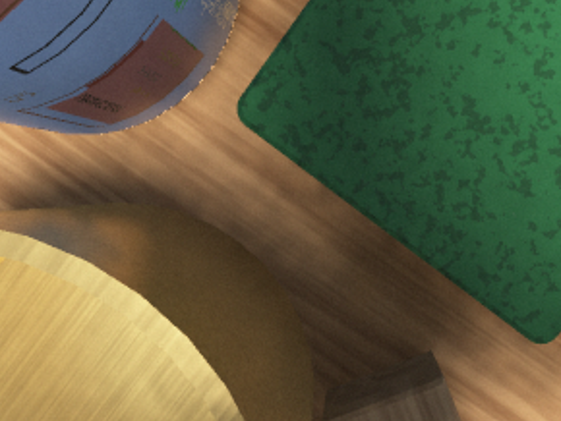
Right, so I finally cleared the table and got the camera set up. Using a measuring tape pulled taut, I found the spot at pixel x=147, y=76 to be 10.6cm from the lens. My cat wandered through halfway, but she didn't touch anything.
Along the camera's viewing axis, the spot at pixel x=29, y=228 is 7.6cm out.
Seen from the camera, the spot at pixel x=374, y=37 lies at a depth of 10.3cm.
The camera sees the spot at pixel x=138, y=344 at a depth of 13.2cm.
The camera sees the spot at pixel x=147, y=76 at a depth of 10.6cm.
